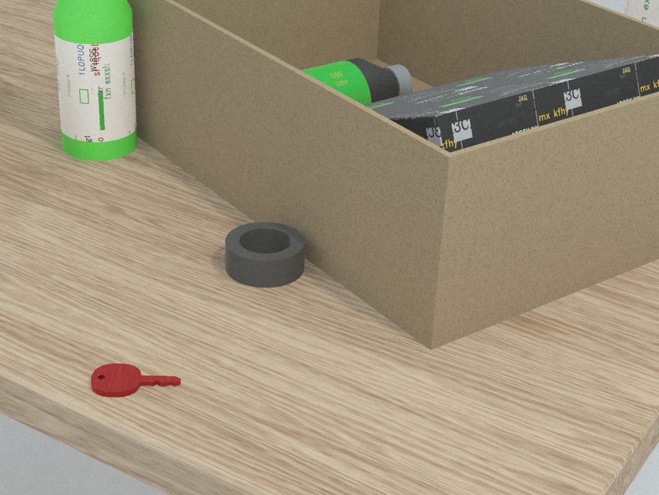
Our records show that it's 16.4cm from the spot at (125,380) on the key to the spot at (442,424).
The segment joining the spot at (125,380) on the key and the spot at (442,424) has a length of 16.4cm.
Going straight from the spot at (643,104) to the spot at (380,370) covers 21.4cm.
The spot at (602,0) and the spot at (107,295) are 270.2cm apart.
